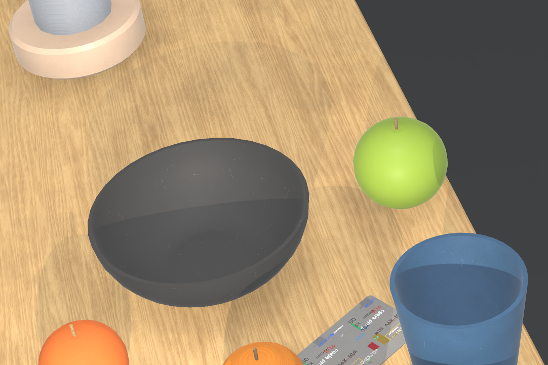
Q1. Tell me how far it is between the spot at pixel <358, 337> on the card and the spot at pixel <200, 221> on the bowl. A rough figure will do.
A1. Straight line: 0.19 m.

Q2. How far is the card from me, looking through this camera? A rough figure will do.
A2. 1.04 m from the camera.

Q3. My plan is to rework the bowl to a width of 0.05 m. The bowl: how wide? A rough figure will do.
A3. Probably around 0.17 m.

